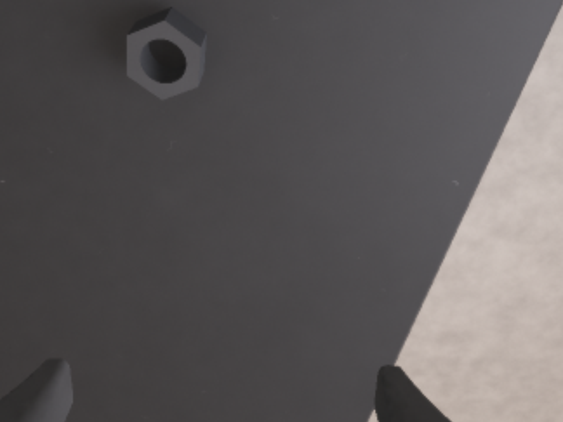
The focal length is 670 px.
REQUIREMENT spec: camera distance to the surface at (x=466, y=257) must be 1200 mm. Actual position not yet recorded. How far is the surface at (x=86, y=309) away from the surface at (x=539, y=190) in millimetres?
1220

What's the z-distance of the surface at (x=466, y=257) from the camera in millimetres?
1551

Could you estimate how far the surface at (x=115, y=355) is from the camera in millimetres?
439

